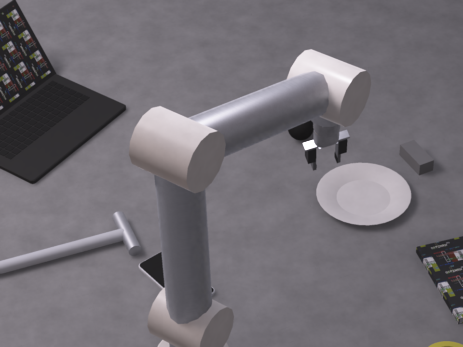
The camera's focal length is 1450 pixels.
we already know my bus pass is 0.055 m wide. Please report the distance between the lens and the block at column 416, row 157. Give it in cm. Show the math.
True span ~ 4.4 cm
Opposite edges: (409, 164), (424, 150)
Span in pixels = sqrt((424 - 409)**2 + (164 - 150)**2) = 21 px
Distance from the camera = focal length * true span / span in pixels = 1450 * 4.4 / 21 = 303.8 cm
